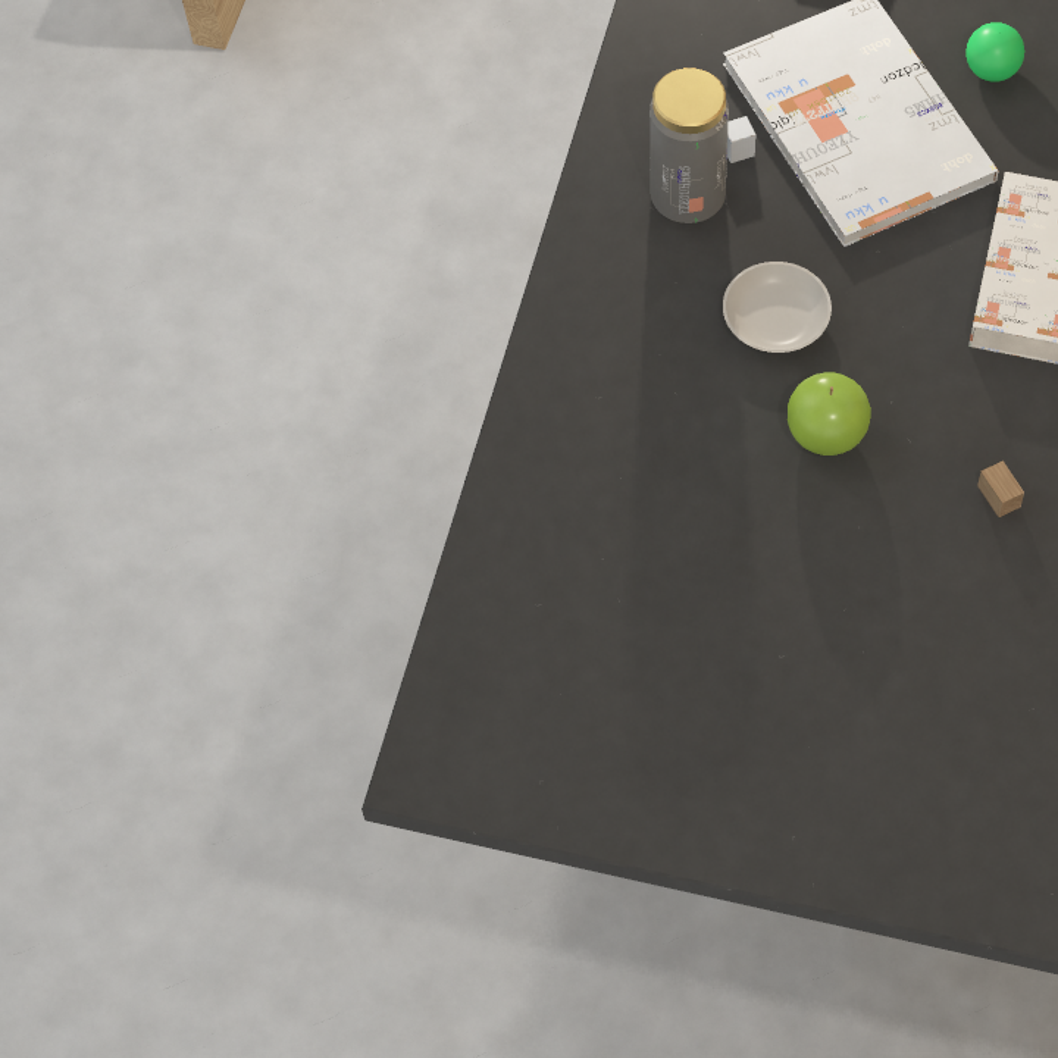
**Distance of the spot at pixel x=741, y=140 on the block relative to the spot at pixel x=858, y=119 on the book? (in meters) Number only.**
0.12

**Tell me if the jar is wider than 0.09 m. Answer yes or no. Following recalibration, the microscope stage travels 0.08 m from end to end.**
No.

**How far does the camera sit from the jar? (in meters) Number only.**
2.22

